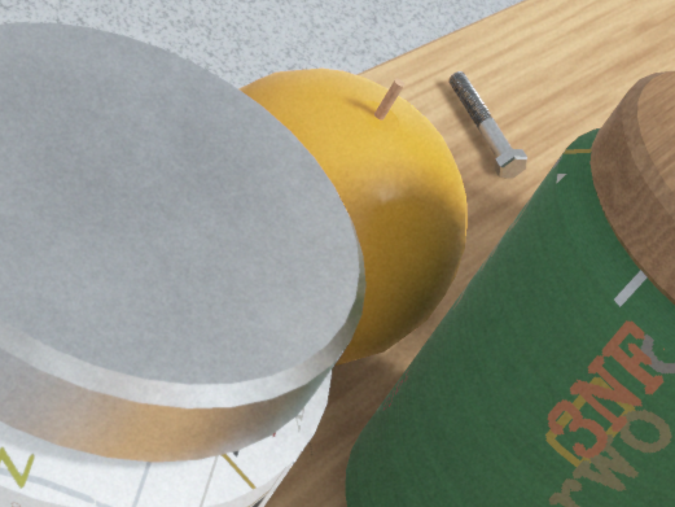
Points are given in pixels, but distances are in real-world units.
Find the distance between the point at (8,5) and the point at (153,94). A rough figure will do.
Roughly 1.57 metres.

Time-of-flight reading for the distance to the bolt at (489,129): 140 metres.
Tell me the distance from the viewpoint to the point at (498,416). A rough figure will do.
Roughly 0.29 metres.

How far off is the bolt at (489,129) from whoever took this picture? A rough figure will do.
Roughly 0.47 metres. The 140 metres figure must have the wrong number or unit.

